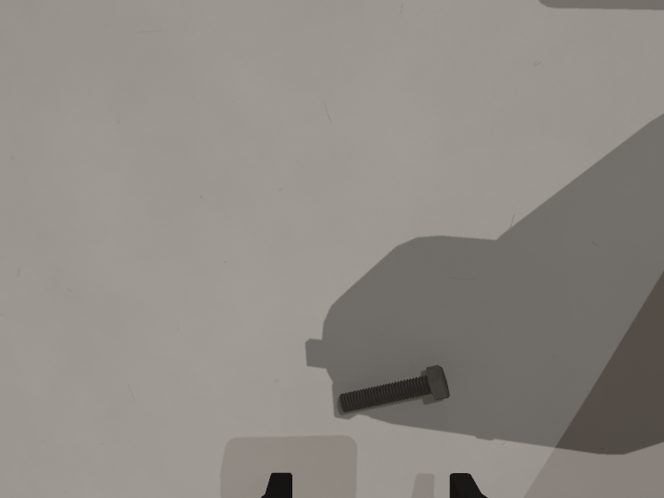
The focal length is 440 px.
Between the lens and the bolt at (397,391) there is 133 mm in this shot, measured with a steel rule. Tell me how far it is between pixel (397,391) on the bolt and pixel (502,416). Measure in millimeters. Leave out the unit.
33
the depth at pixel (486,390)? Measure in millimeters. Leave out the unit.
134
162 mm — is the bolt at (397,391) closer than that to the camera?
yes
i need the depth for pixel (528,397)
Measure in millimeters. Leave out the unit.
131
